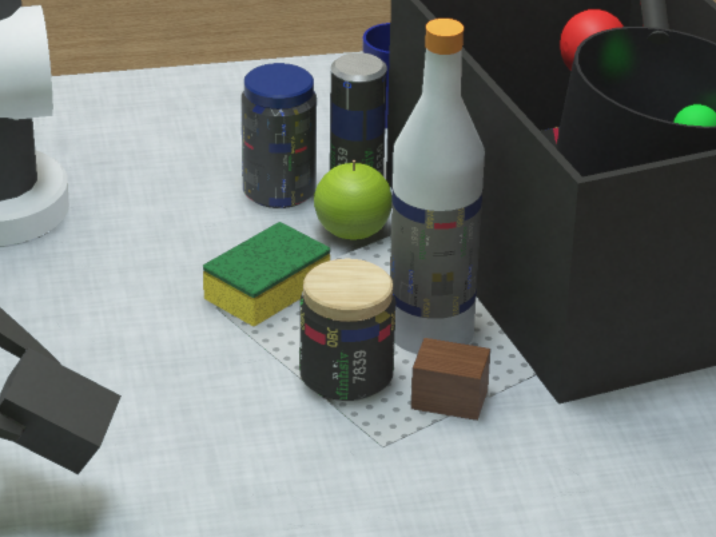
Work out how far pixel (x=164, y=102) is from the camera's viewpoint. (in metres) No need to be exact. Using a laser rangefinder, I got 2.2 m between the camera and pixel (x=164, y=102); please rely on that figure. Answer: 2.2 m
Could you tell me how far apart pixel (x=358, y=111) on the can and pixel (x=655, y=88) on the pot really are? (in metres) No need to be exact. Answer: 0.3 m
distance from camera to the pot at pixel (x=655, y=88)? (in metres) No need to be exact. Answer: 1.9 m
